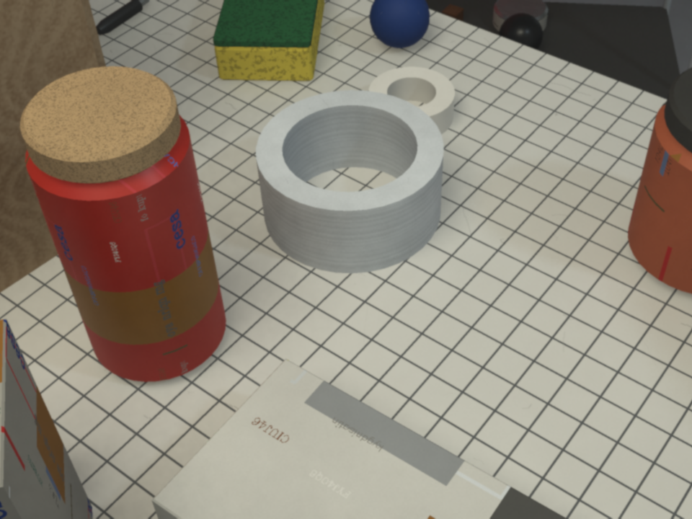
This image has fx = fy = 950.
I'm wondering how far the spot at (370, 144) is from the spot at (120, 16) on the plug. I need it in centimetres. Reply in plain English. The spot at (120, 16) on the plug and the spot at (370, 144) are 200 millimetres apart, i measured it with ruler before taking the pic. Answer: The straight-line distance between the spot at (120, 16) on the plug and the spot at (370, 144) is 20 cm.
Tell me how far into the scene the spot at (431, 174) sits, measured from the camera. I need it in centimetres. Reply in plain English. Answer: The camera is separated from the spot at (431, 174) by 41.4 cm.
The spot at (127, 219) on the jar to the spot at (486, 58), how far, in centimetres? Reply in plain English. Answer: Taking depth into account, the spot at (127, 219) on the jar and the spot at (486, 58) are 28.5 cm apart.
